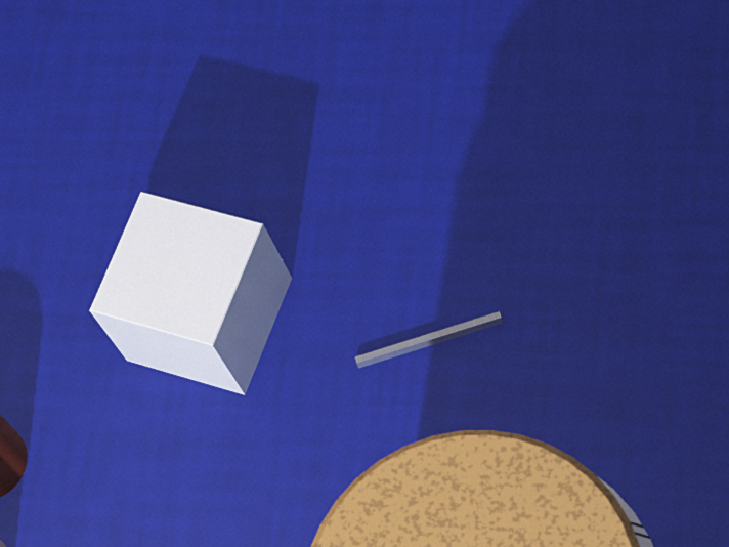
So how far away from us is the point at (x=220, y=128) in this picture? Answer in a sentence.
The z-distance from the camera to the point at (x=220, y=128) is 741 millimeters.
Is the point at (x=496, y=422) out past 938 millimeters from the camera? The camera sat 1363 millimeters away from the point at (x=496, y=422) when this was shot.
Yes
